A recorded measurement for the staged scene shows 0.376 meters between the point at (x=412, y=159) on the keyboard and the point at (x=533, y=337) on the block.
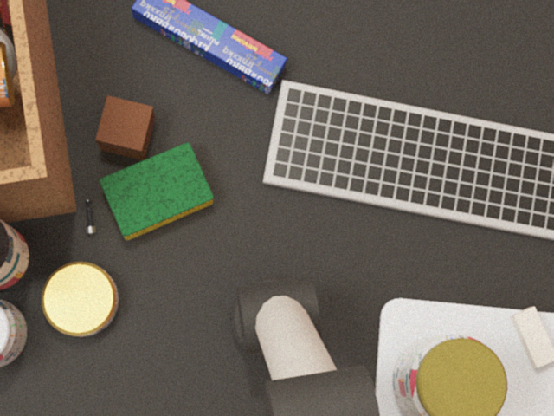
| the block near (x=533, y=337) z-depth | 1.059 meters |
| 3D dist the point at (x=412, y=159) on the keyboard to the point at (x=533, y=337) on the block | 0.376 meters |
